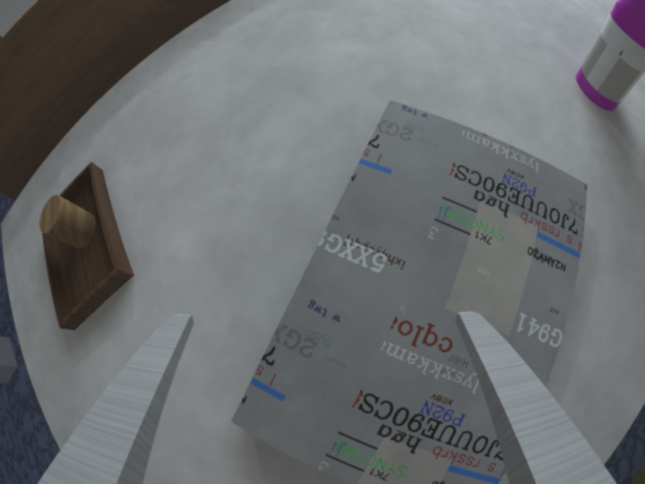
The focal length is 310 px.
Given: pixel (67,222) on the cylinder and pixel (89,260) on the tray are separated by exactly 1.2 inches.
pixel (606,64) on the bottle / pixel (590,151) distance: 2.7 inches
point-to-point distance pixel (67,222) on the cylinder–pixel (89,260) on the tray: 1.2 inches
